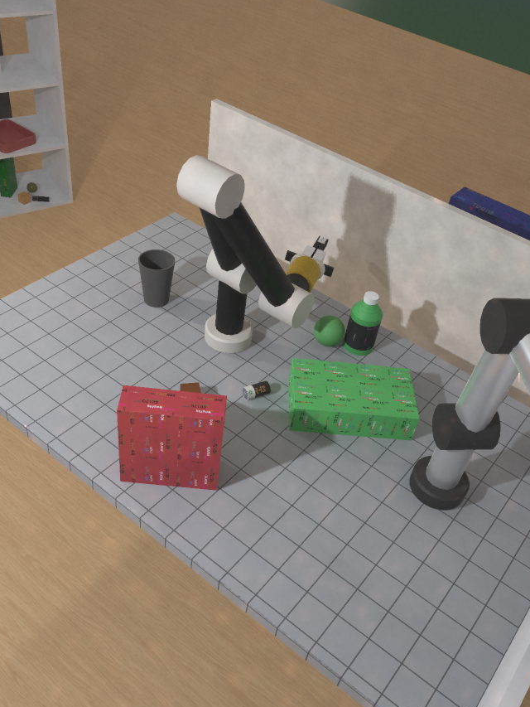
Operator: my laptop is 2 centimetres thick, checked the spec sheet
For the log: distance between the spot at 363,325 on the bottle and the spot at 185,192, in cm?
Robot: 48 centimetres
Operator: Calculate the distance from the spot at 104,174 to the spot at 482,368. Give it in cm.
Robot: 264 centimetres
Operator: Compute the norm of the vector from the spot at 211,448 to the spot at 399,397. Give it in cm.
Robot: 41 centimetres
